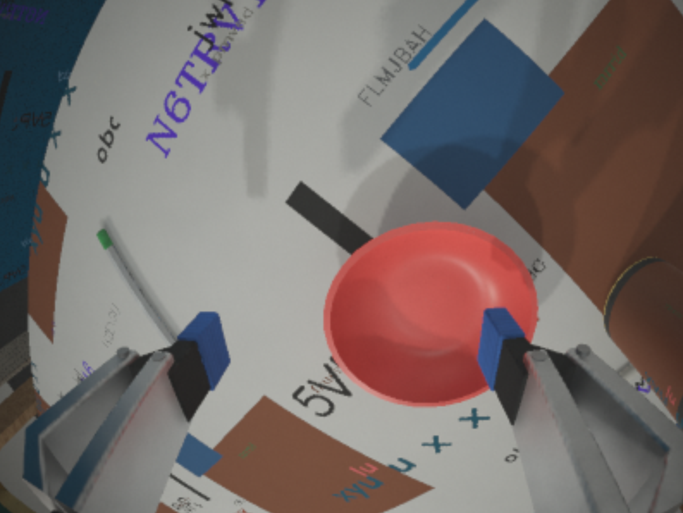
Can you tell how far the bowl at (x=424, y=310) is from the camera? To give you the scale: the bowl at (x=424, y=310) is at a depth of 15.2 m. It looks closer to 15.2 centimetres, so I'd double-check that 15.2 m.
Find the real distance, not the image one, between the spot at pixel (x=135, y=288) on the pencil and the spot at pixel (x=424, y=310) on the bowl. 16.7 centimetres
